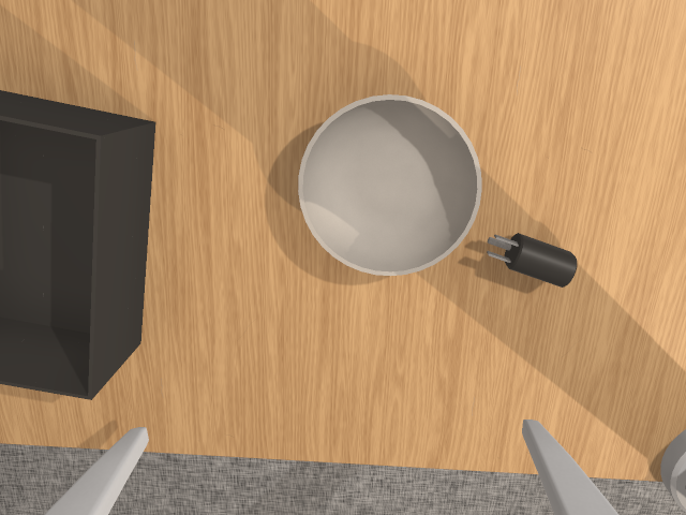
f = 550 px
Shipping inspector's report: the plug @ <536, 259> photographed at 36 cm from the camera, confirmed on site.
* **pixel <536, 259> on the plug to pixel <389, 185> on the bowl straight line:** 11 cm
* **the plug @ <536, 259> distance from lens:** 36 cm
